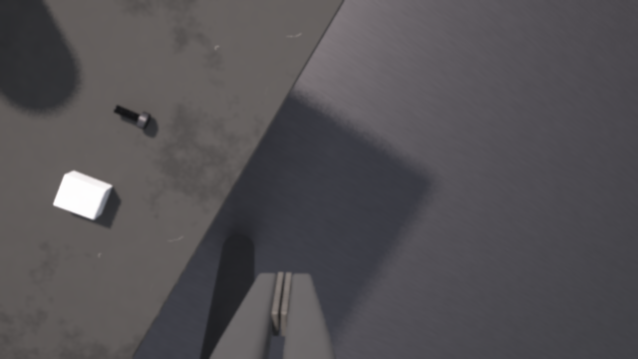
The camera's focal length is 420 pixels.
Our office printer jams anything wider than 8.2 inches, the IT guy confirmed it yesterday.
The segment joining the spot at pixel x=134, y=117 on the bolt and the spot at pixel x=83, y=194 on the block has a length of 3.1 inches.
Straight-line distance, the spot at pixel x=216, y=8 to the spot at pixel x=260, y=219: 33.7 inches.
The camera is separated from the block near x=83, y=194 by 13.9 inches.
